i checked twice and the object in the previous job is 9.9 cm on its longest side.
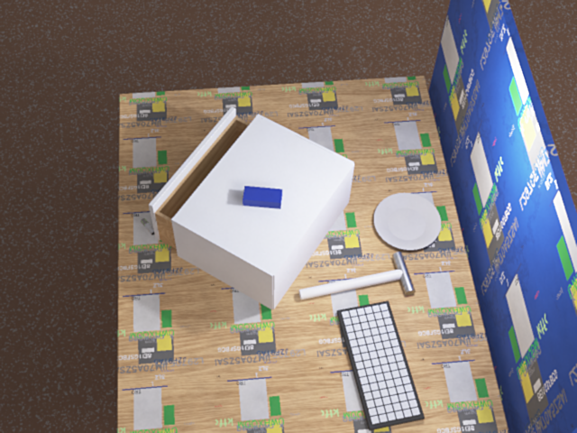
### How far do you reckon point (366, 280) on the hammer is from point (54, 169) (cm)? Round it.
145

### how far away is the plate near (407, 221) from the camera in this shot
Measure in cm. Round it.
226

